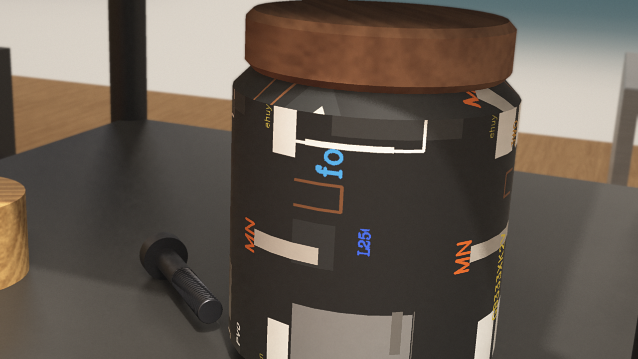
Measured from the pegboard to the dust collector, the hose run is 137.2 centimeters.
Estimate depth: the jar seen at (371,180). About 20.5 centimeters.
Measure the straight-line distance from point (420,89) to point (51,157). About 28.3 centimeters.
